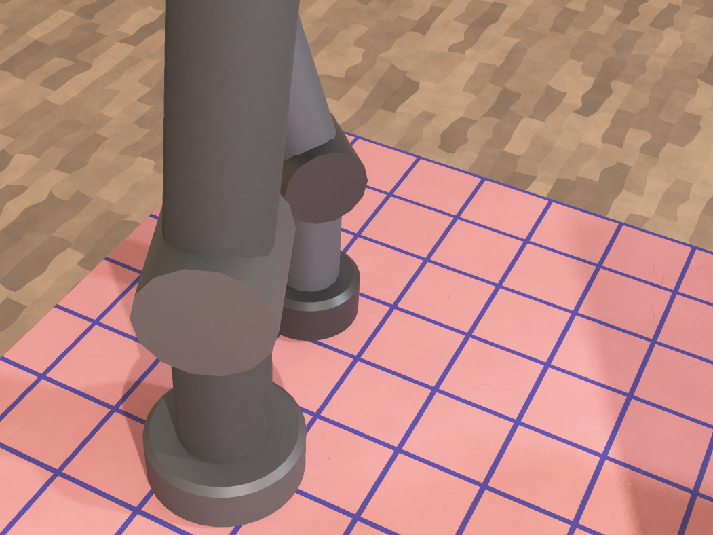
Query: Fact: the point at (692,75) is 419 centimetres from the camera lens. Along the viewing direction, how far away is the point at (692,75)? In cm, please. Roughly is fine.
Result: 419 centimetres
